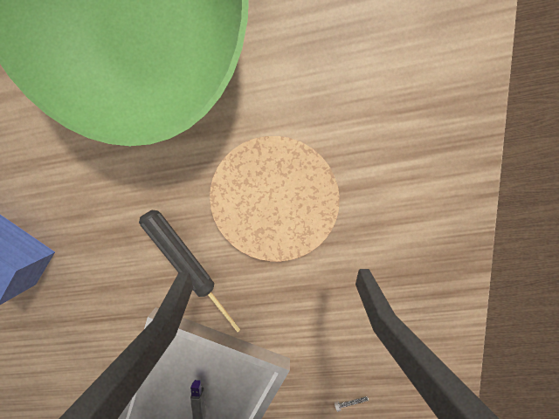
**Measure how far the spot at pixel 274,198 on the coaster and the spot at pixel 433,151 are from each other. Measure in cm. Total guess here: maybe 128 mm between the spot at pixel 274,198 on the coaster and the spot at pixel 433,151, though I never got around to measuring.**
A string stretched from the spot at pixel 274,198 on the coaster to the spot at pixel 433,151 would measure 11.1 centimetres.

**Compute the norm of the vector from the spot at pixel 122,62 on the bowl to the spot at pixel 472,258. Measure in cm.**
The distance from the spot at pixel 122,62 on the bowl to the spot at pixel 472,258 is 27.9 centimetres.

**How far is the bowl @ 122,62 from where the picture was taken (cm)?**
The camera sees the bowl @ 122,62 at a depth of 15.1 centimetres.

